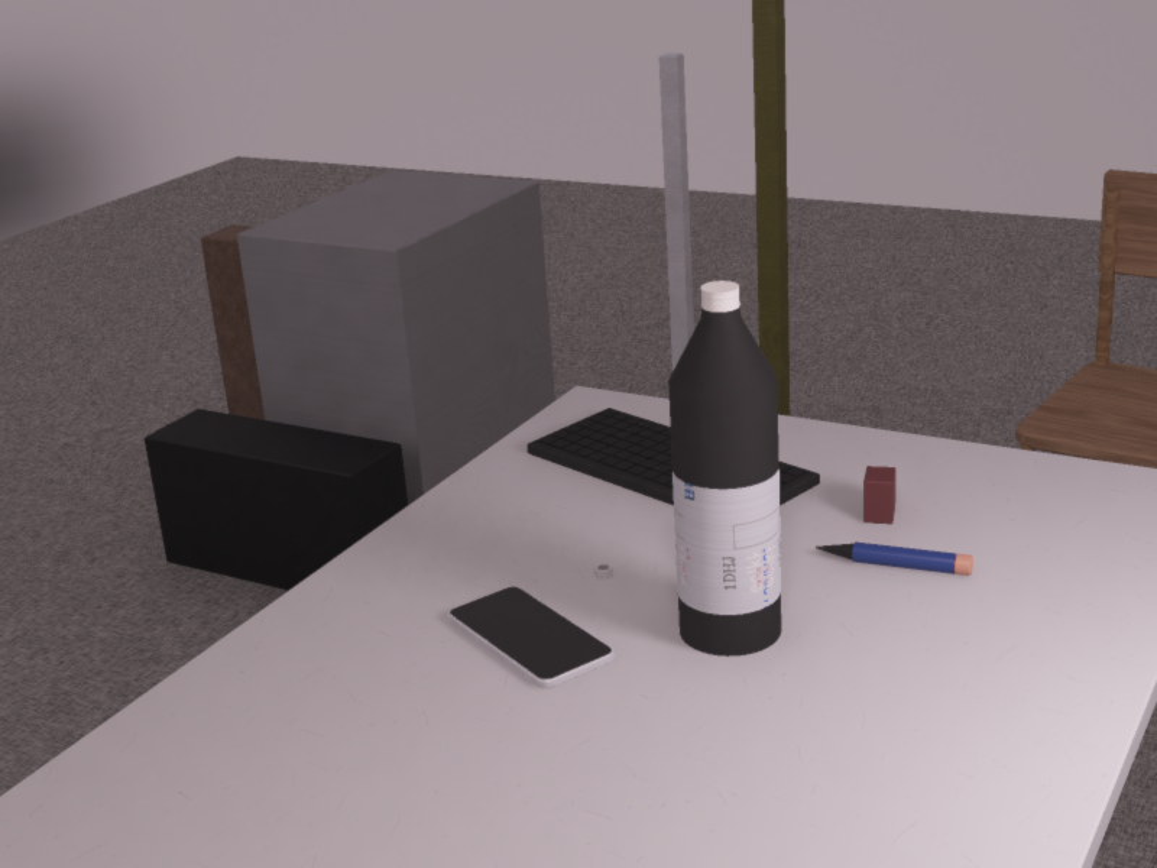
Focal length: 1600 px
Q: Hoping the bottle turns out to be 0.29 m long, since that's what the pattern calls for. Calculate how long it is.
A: 0.32 m
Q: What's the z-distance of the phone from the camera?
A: 1.38 m
